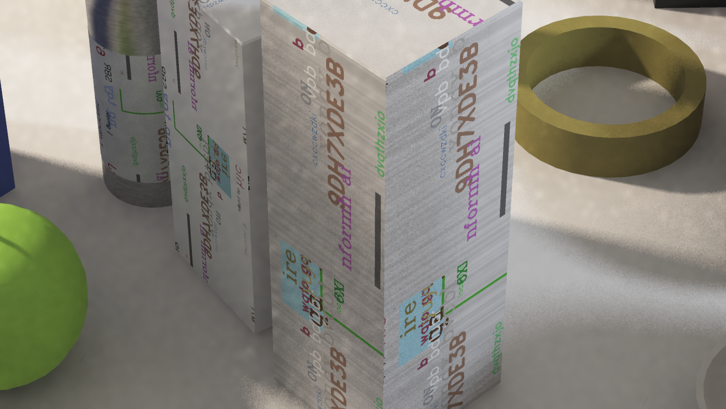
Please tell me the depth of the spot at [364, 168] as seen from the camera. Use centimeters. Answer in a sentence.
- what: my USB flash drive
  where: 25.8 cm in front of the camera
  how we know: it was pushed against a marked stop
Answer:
Measured from the camera, the spot at [364, 168] is 79 cm away.
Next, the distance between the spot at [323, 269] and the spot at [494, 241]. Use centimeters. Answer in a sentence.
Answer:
Measured point to point, the spot at [323, 269] and the spot at [494, 241] are 6.9 cm apart.
